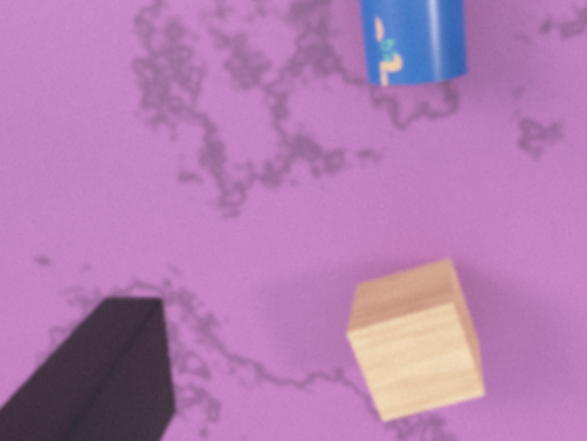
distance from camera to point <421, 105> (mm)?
About 257 mm
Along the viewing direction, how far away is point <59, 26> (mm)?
About 271 mm
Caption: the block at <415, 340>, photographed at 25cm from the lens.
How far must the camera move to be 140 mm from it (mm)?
110 mm
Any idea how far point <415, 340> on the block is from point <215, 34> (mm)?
About 127 mm
